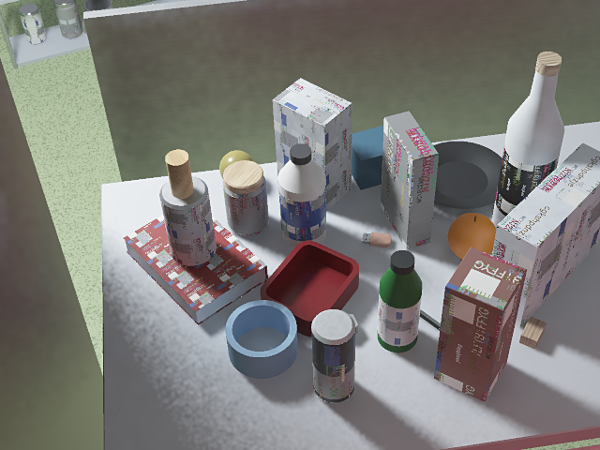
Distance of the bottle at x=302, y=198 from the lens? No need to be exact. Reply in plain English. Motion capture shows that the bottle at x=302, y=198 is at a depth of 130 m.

It looks closer to 132 cm, so I'd double-check that 130 m.

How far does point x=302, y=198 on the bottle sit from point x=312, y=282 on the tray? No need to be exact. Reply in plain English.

My estimate is 12 cm.

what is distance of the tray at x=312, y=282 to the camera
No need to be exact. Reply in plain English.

The depth is 135 cm.

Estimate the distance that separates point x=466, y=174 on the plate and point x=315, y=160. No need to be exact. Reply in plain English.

~26 cm

